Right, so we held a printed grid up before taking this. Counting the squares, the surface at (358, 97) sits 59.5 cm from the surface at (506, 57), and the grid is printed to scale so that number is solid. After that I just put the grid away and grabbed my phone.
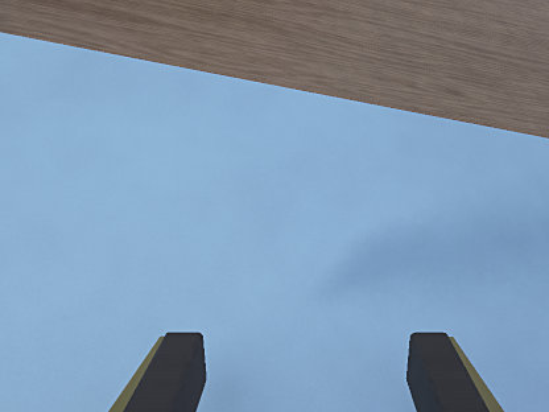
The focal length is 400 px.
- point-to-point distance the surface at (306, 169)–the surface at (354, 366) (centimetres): 7.7
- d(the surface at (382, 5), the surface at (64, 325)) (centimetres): 142.3
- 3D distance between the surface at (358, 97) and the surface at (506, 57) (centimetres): 59.5
